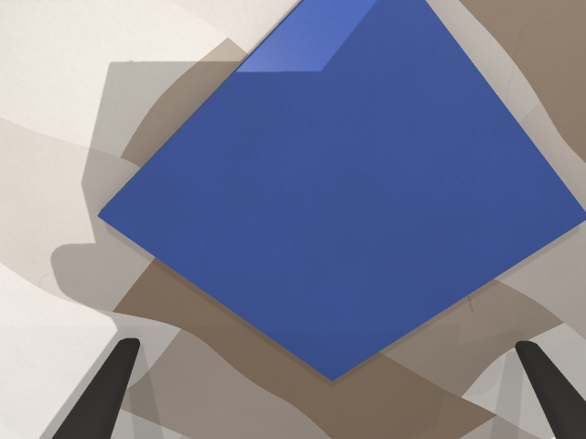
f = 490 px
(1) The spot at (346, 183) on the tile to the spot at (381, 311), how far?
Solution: Roughly 1.5 inches
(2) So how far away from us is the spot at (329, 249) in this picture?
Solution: Roughly 4.4 inches
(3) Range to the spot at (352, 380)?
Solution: Roughly 5.5 inches
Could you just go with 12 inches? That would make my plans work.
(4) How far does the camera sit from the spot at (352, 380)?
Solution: Roughly 5.5 inches
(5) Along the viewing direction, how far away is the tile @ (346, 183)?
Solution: Roughly 4 inches
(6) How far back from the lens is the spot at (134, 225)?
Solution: Roughly 4.2 inches
